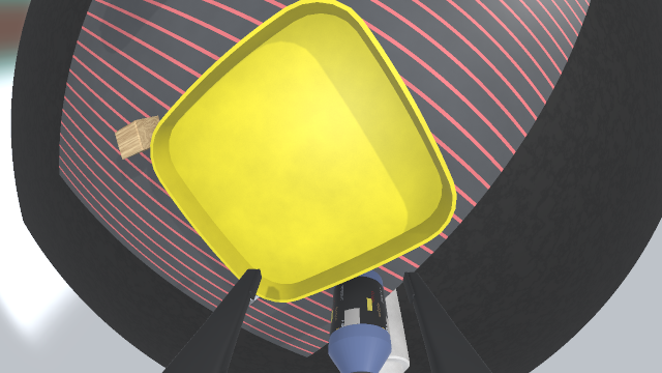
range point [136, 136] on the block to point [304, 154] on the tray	6.8 in
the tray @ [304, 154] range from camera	8.5 in
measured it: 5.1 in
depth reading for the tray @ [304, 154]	5.1 in
